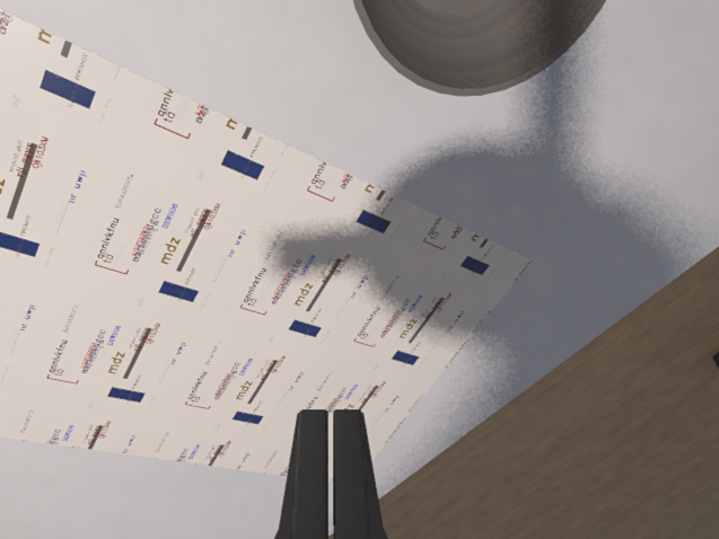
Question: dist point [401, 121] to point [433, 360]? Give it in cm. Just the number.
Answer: 16.3

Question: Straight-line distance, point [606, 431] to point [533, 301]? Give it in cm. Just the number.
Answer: 182.1

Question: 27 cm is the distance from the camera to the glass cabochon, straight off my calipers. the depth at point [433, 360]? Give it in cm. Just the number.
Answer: 34.8

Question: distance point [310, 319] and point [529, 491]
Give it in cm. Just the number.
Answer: 197.4

